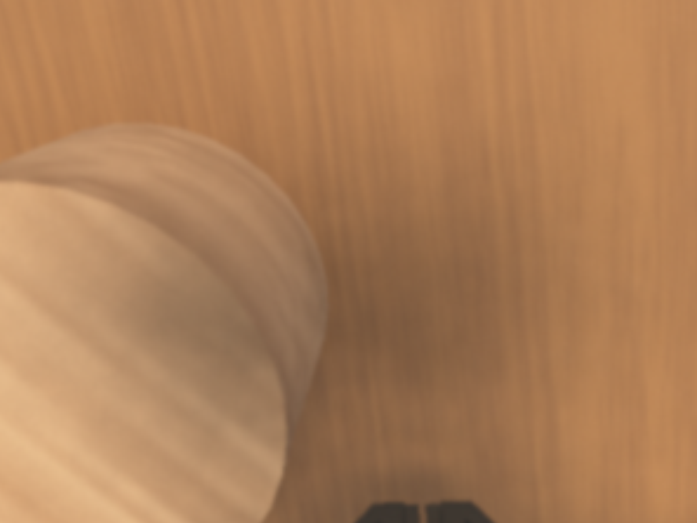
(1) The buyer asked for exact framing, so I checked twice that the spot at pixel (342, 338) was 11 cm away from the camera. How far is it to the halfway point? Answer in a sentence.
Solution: It works out to 5.5 cm.
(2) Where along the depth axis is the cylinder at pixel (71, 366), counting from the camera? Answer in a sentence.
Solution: The range from the camera to the cylinder at pixel (71, 366) is 7.8 cm.
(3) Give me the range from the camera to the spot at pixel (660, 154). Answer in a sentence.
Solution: The spot at pixel (660, 154) has a depth from the camera of 9.5 cm.
